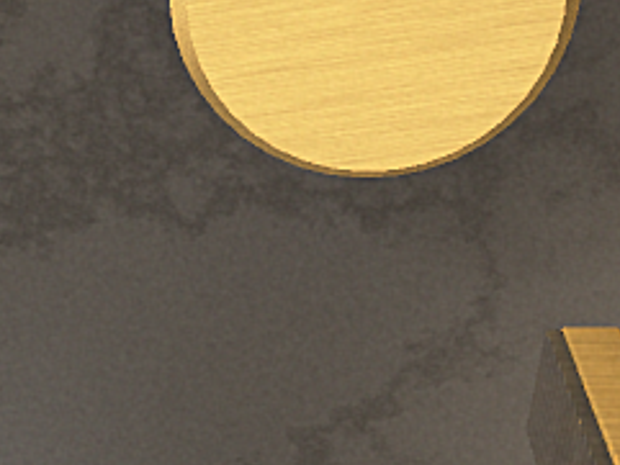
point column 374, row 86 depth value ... 19.8 cm
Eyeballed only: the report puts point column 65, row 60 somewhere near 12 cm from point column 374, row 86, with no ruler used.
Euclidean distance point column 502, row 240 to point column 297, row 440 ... 9.7 cm
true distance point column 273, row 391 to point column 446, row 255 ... 7.1 cm
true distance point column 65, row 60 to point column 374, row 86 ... 8.3 cm
